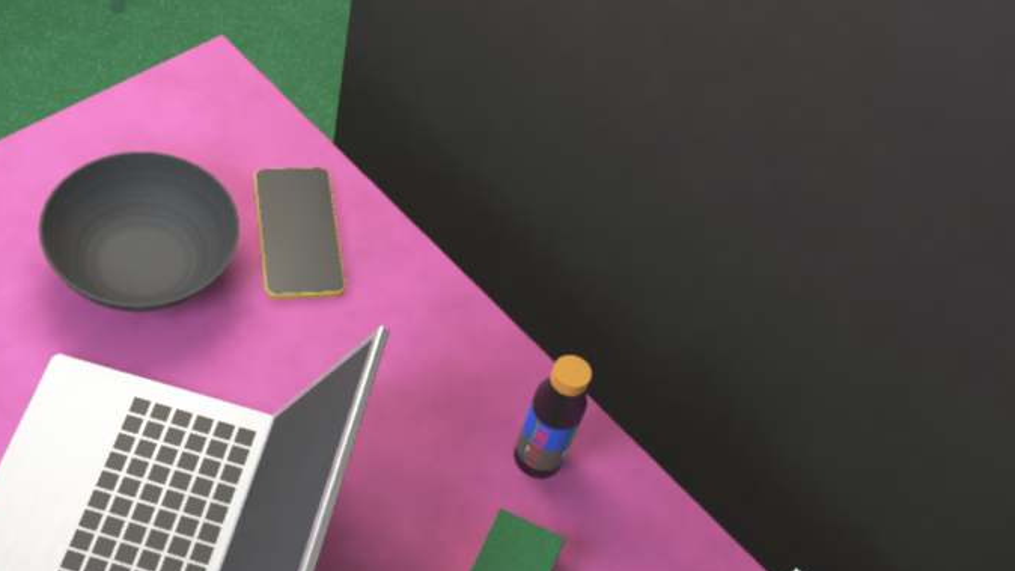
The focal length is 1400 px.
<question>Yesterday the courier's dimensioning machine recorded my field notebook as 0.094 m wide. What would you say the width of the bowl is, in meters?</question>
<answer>0.181</answer>
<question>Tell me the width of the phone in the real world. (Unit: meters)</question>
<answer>0.074</answer>
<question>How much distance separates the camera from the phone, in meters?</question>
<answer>1.342</answer>
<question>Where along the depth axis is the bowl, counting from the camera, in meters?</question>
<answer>1.335</answer>
